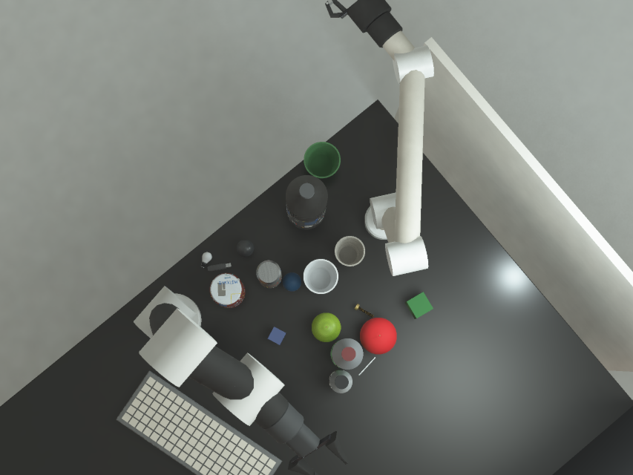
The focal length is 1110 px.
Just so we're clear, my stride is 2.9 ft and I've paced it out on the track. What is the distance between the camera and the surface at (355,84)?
10.9 ft
